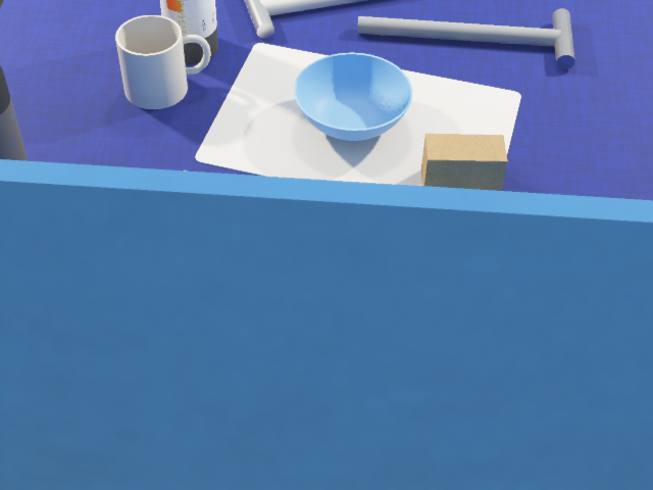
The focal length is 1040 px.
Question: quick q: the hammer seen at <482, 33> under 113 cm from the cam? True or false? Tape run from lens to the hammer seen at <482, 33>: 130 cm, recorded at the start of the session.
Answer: false

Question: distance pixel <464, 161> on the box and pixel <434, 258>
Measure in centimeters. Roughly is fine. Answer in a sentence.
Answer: Measured in 3D, the distance from pixel <464, 161> on the box to pixel <434, 258> is 49 cm.

